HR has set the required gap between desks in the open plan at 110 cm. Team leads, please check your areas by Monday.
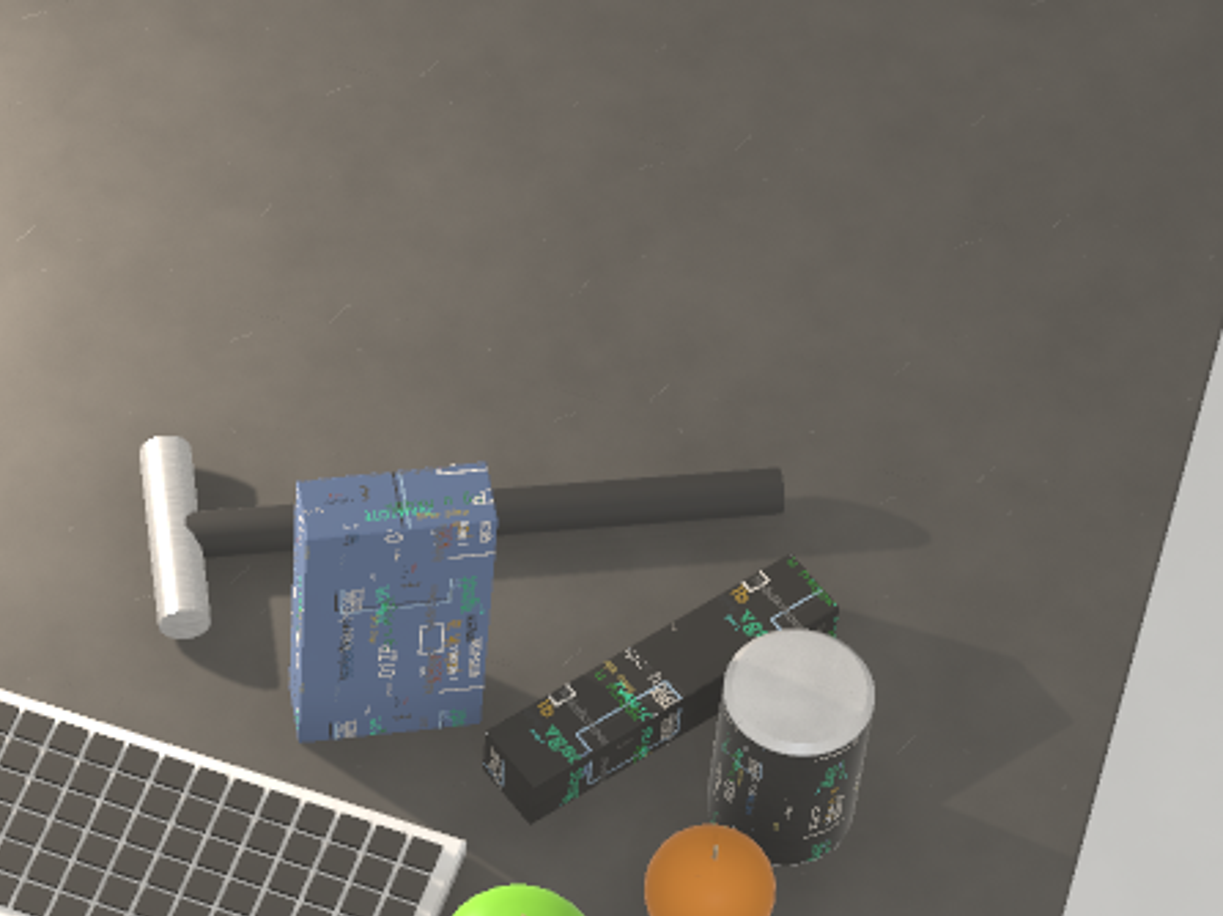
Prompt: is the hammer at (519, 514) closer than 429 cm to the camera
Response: yes

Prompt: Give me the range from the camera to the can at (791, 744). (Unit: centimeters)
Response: The camera is separated from the can at (791, 744) by 281 cm.

